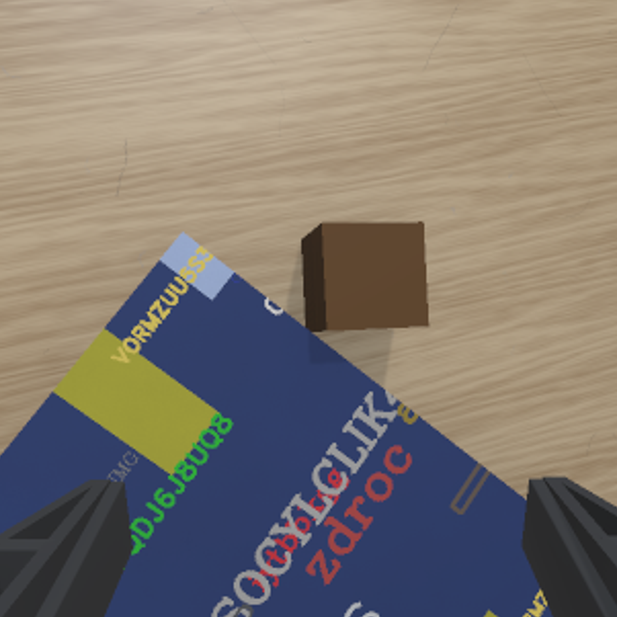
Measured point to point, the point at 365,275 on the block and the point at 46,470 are 12.5 cm apart.
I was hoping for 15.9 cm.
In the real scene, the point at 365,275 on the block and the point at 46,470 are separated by 12.5 cm, point to point.
